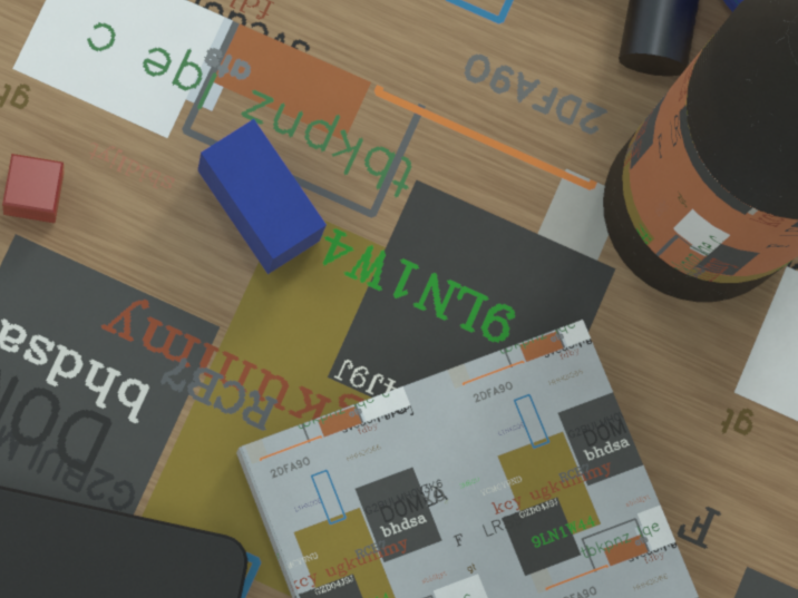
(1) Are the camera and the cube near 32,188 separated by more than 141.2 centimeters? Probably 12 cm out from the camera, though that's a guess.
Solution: No.
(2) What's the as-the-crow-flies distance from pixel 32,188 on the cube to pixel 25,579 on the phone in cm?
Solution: 14.9
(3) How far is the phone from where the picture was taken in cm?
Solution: 102.2
